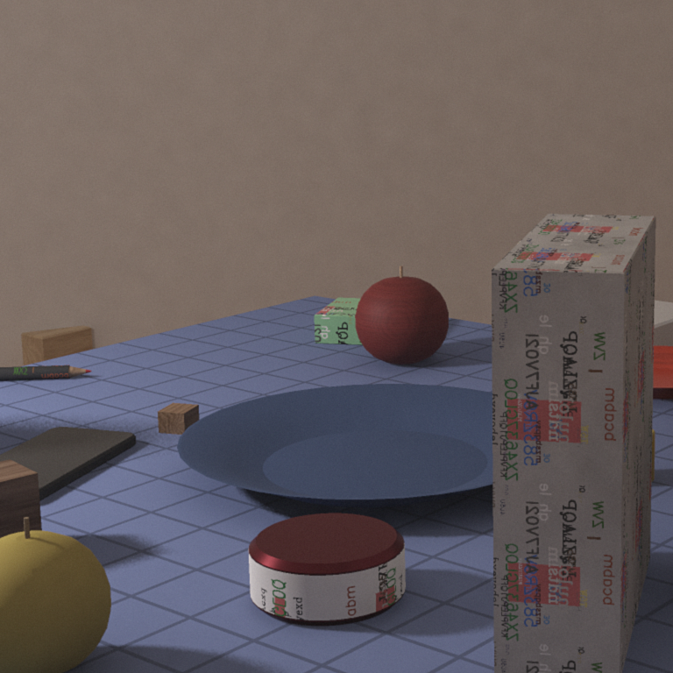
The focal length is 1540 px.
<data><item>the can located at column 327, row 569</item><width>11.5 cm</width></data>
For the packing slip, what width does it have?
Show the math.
Physical size: about 11.5 cm (from the question)
Answer: 11.5 cm
